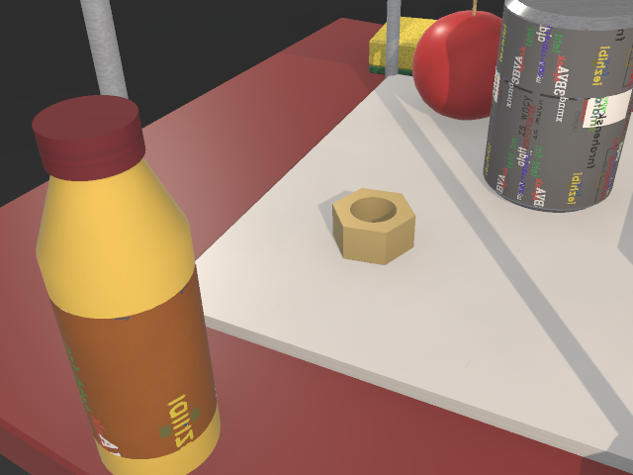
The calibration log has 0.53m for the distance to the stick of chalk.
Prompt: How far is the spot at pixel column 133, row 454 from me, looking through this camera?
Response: Depth: 0.254m.

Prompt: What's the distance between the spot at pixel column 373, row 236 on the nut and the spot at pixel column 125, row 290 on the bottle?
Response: Around 0.164m.

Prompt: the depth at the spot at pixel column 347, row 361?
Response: It's roughly 0.304m from the lens.

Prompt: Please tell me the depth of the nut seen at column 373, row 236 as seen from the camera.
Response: Around 0.35m.

